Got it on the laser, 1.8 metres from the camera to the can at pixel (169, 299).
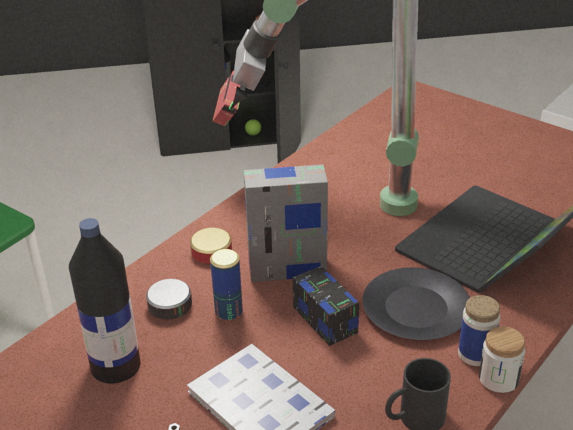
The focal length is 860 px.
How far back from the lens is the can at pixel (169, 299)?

1.8 metres.

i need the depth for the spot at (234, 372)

Roughly 1.65 metres.

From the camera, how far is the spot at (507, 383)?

Roughly 1.6 metres.

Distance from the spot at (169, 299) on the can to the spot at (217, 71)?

Roughly 2.2 metres.

